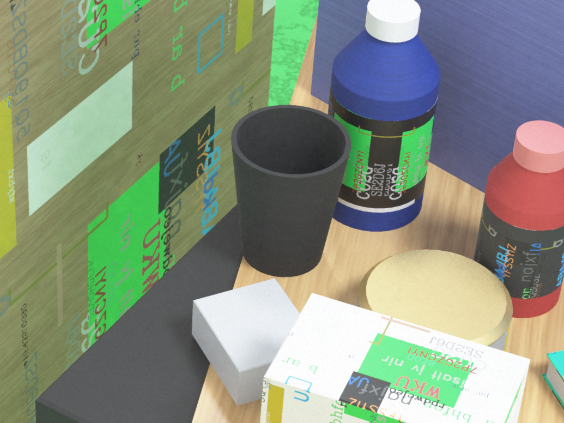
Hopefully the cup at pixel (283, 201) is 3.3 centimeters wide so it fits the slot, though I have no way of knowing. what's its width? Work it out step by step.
Distance ≈ 102.3 cm
Endpoints: (236, 195), (340, 185)
Size in pixels = √((340 - 236)² + (195 - 185)²) = 104 px
Focal length ≈ 1820 px
Actual size = distance · size in pixels / focal length = 102.3 · 104 / 1820 = 5.8 cm
